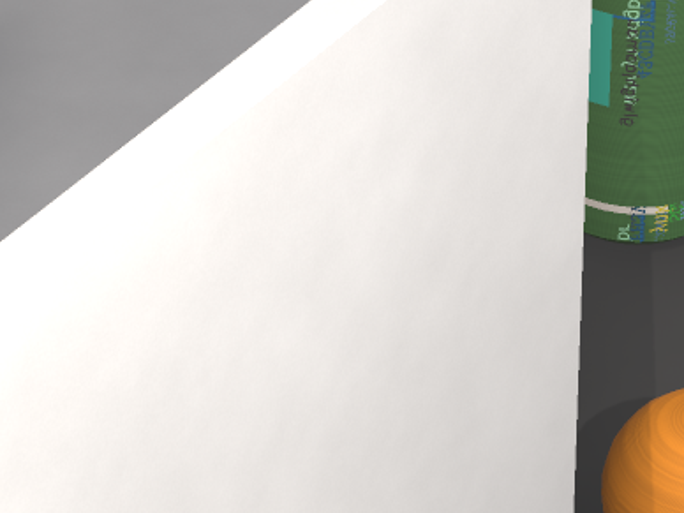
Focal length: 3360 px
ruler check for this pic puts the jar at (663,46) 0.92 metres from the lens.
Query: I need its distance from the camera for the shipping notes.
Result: That's 0.92 metres.
